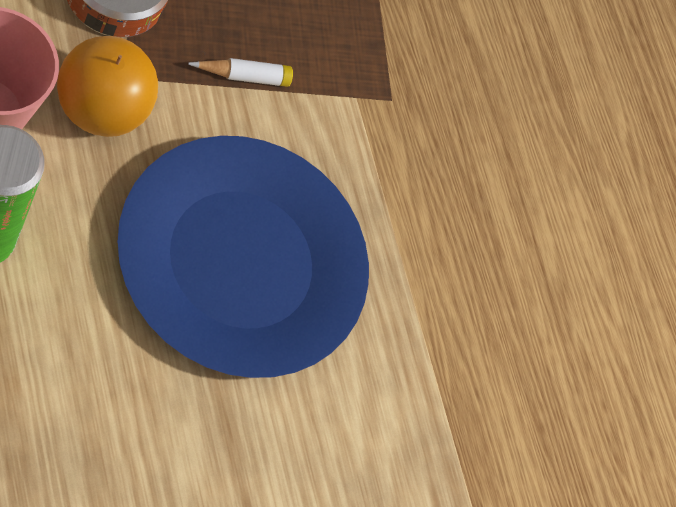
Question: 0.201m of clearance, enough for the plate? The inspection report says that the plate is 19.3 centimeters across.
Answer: yes

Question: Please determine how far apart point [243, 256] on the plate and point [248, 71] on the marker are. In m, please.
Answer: roughly 0.154m

